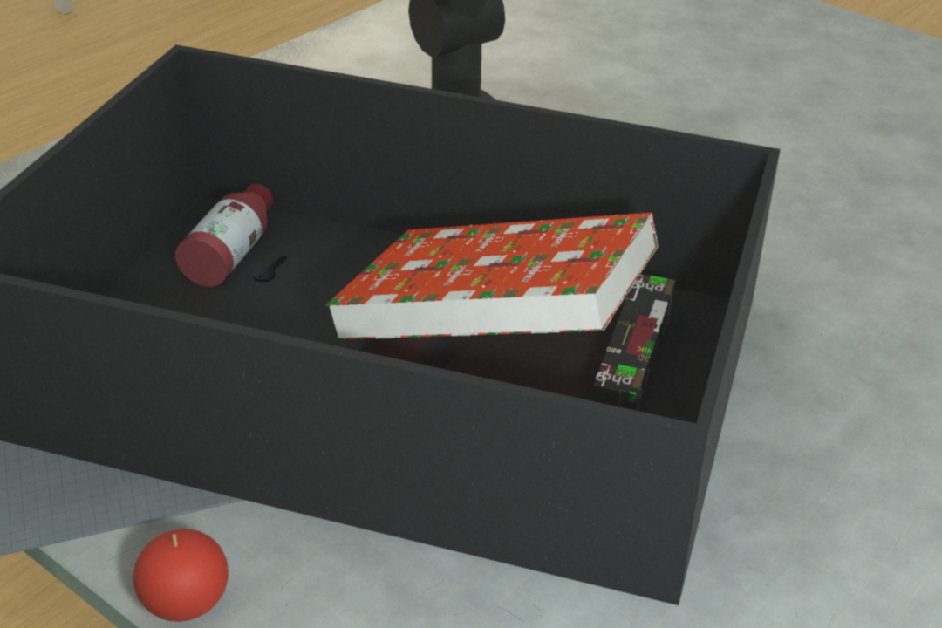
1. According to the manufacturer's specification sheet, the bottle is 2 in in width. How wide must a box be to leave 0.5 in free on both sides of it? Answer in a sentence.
It works out to 3 in.
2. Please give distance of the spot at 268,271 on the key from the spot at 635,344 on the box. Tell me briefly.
Straight line: 14.8 in.
